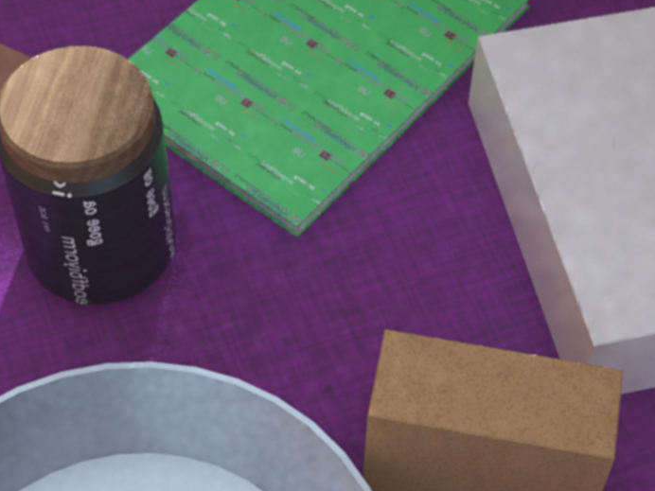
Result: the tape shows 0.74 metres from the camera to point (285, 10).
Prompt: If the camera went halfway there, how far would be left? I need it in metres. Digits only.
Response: 0.37

